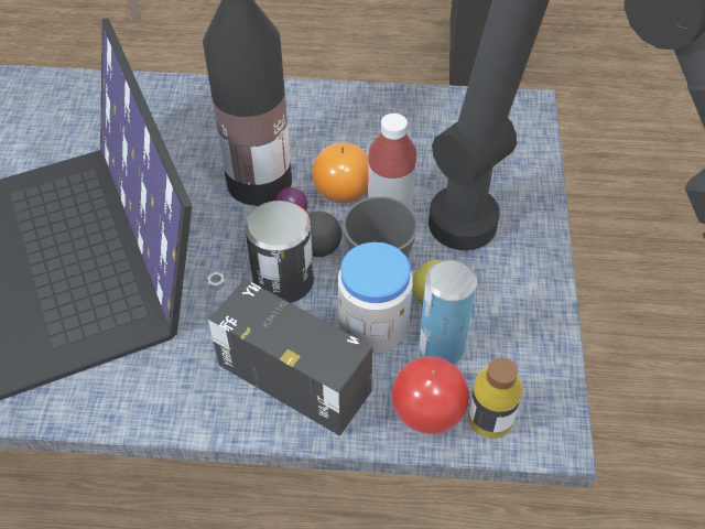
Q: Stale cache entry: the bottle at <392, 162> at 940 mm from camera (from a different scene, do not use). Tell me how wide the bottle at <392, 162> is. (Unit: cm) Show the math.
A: Distance ≈ 103.5 cm
Endpoints: (369, 159), (416, 162)
Apparent size = √((416 − 369)² + (162 − 159)²) = 47 px
Focal length ≈ 870 px
Physical size = distance × apparent size ÷ focal length = 103.5 × 47 ÷ 870 = 5.6 cm
